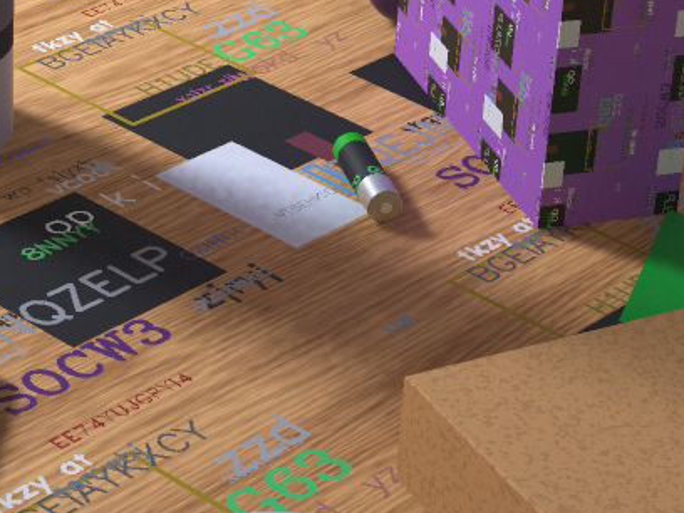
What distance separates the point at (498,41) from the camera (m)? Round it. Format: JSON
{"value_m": 1.04}

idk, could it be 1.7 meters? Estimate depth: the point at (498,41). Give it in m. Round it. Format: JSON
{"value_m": 1.04}

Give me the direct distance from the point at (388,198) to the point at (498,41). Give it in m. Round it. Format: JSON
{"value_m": 0.08}

